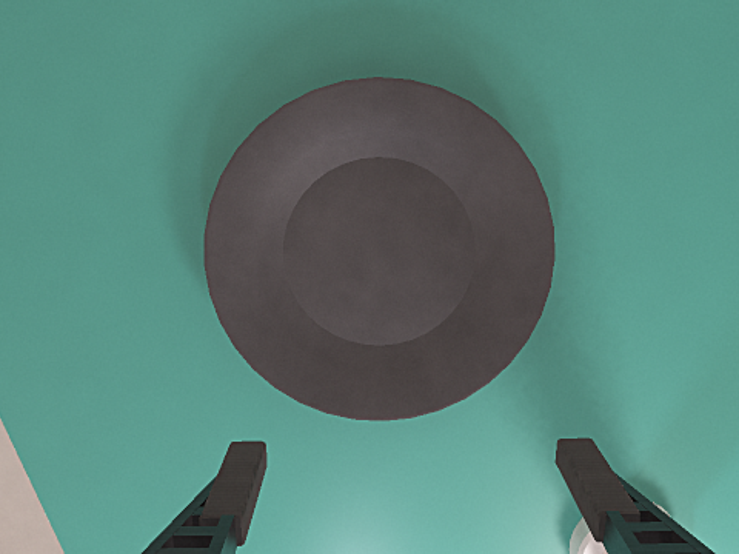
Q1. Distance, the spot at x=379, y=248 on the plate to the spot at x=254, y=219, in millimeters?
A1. 90 mm

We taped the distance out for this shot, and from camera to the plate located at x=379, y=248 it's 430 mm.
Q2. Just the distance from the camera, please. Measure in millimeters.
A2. 430 mm

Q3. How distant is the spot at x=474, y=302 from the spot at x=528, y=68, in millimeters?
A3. 165 mm

